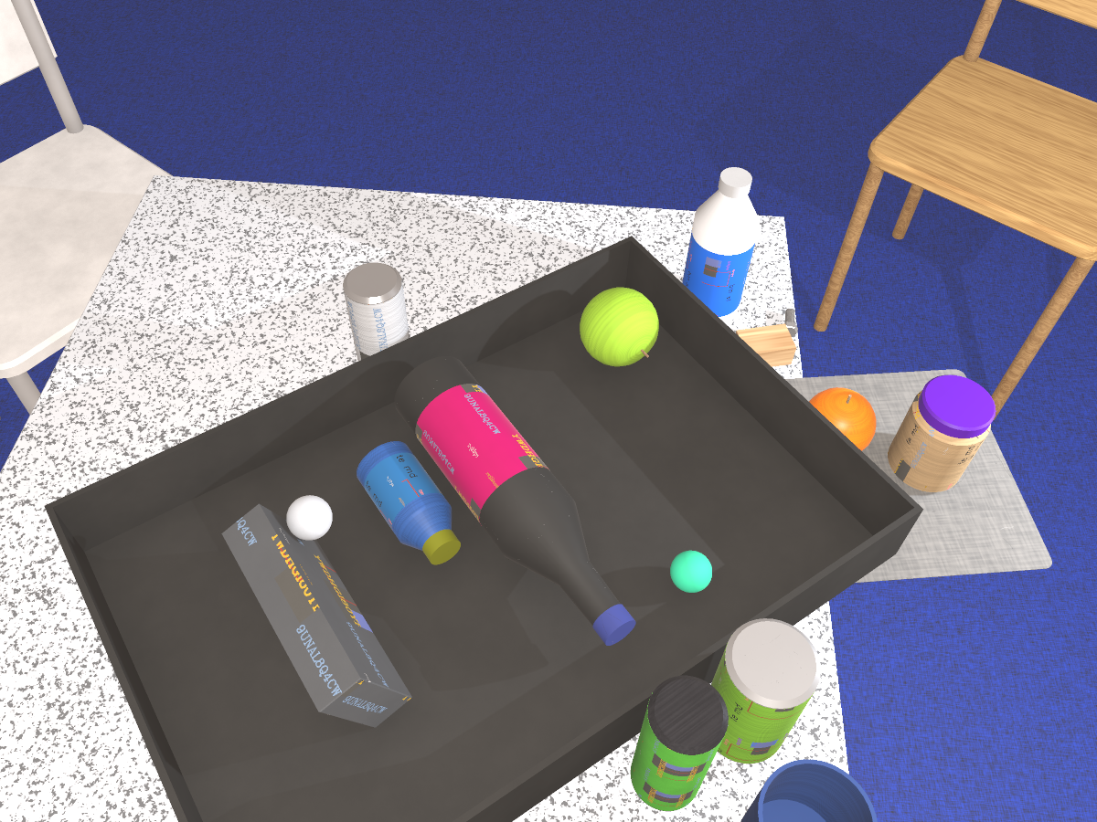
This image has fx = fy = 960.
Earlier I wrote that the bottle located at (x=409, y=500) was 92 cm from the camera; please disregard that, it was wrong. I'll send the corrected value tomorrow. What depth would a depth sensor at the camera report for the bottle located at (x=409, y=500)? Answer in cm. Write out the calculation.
Actual size ≈ 5.2 cm
Edges: (386, 521), (437, 487)
Size in the image = √((437 - 386)² + (521 - 487)²) = 61 px
Distance = focal length × actual size / size in the image = 960 × 5.2 / 61 = 81.8 cm
